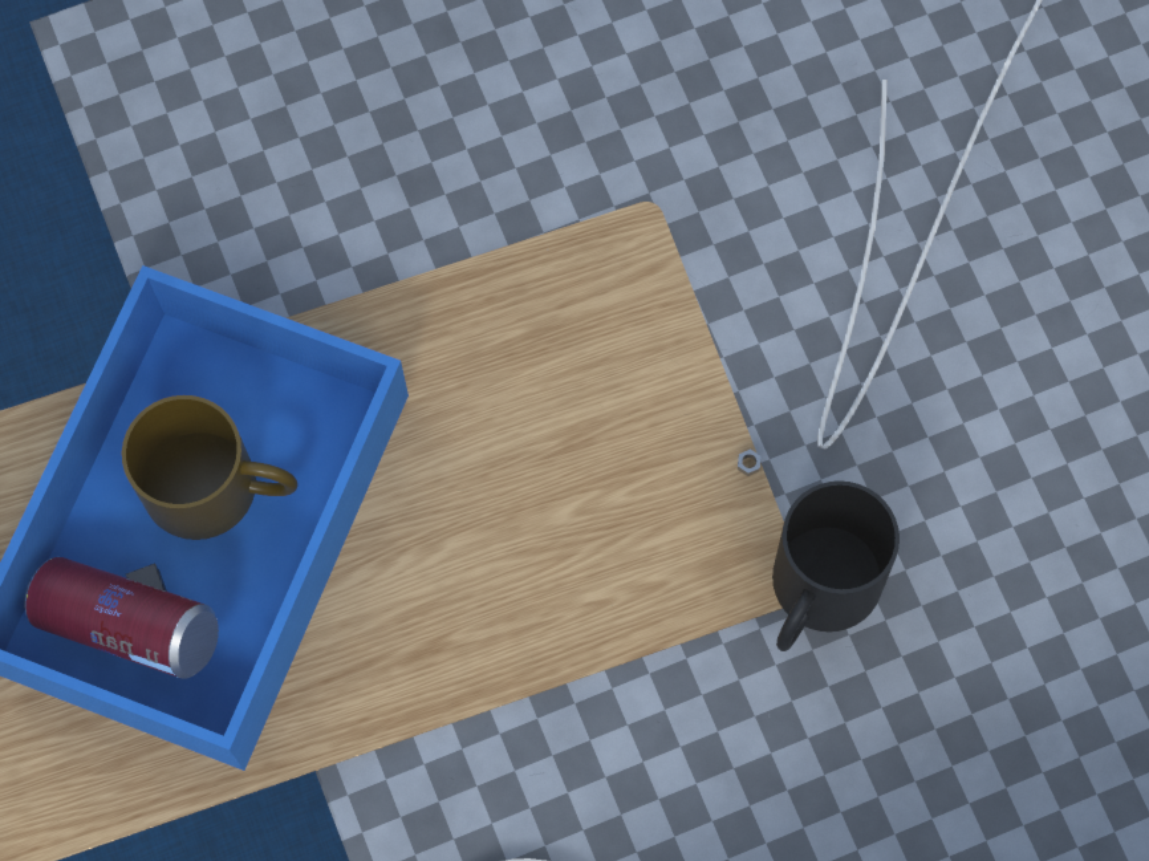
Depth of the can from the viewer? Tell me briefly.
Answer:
In camera coordinates, the can has a depth of 1.73 m.
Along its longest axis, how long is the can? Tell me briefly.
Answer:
Along its longest axis, the can measures 0.14 m.
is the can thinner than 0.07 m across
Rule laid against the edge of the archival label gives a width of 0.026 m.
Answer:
yes
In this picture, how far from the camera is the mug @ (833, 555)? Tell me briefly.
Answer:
The range from the camera to the mug @ (833, 555) is 1.83 m.
